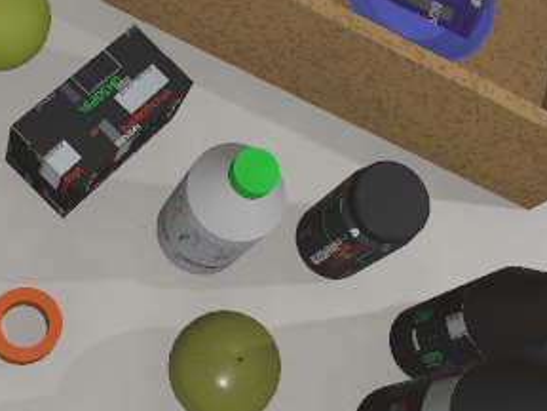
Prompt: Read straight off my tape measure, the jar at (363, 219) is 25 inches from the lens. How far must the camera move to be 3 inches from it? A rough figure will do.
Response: 22 inches.

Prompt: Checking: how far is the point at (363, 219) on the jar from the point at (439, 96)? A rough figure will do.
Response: Roughly 5 inches.

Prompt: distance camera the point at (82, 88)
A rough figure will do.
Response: Roughly 25 inches.

